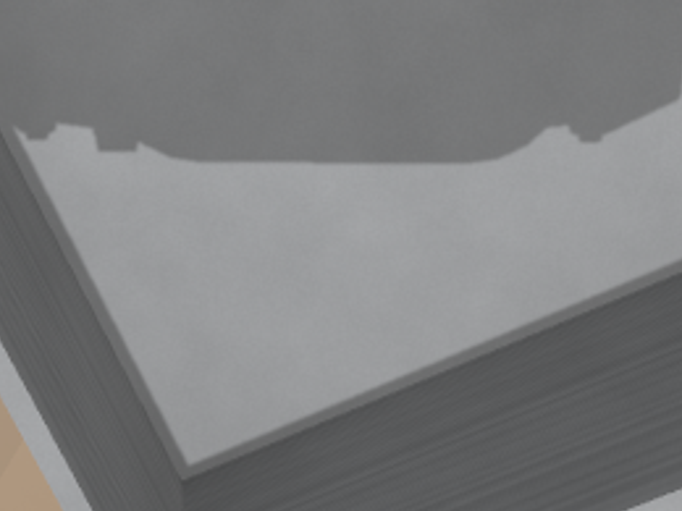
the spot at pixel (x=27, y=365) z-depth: 21.1 cm
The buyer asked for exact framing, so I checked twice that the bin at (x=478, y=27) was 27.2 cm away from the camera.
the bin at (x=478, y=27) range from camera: 27.2 cm
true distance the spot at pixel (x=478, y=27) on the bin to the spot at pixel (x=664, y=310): 7.2 cm
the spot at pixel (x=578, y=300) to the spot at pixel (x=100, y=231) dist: 10.8 cm
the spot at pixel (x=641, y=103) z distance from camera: 28.2 cm
